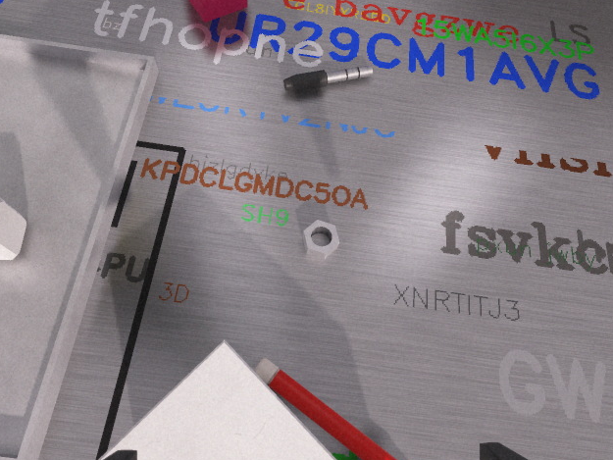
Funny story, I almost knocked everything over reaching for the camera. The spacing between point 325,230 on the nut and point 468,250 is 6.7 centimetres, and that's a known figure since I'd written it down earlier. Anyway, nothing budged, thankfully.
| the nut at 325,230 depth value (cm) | 19.8 |
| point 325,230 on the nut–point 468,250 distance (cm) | 6.7 |
